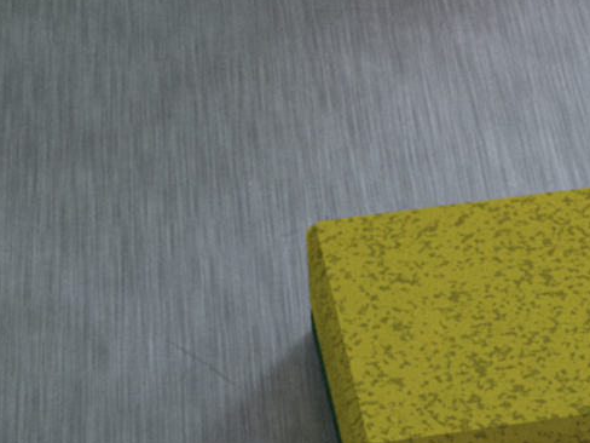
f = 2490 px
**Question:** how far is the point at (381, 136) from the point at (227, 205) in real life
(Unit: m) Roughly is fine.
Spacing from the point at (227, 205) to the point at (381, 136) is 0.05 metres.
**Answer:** 0.05 metres

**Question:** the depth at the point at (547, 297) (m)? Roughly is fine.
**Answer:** approximately 0.57 metres

